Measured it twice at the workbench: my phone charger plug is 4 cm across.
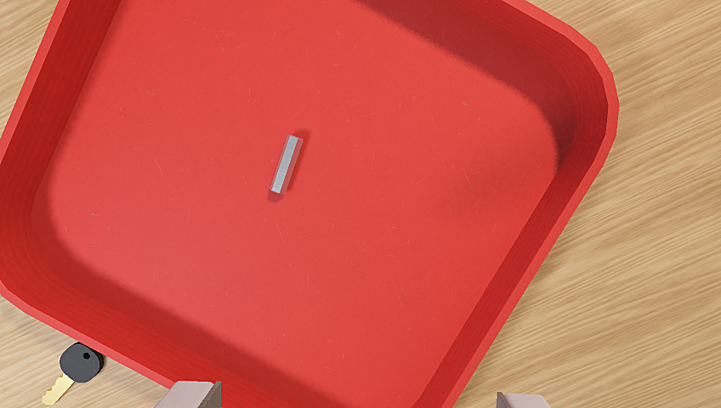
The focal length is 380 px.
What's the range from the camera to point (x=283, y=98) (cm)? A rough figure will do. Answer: 20 cm
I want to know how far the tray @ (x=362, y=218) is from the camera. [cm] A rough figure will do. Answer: 20 cm
